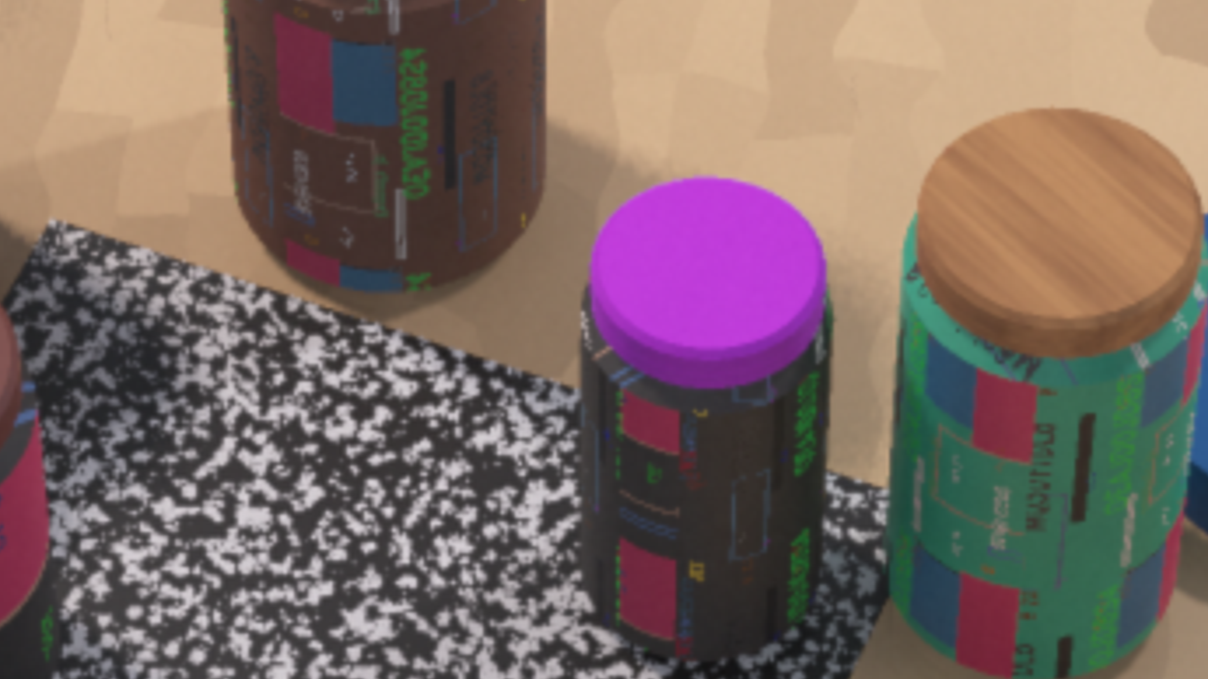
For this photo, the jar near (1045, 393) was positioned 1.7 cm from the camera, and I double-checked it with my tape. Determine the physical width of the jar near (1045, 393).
0.07 m
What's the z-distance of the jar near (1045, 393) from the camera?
It looks closer to 1.67 m, so I'd double-check that 1.7 cm.
